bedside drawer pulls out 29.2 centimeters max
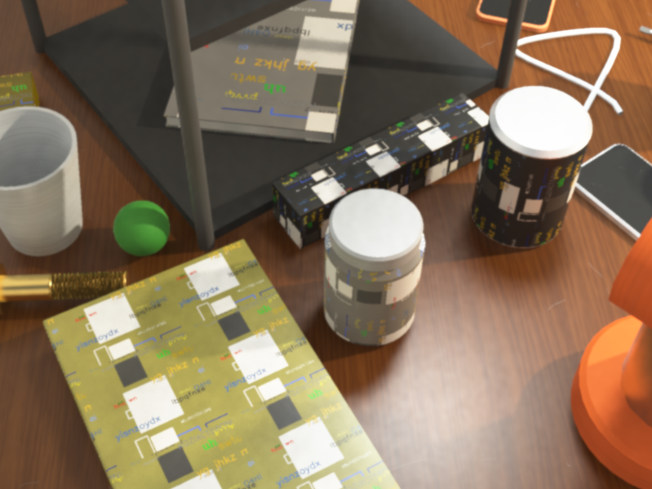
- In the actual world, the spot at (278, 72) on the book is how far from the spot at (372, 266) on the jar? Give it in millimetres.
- Just about 289 millimetres.
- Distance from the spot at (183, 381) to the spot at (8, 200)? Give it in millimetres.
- They're about 183 millimetres apart.
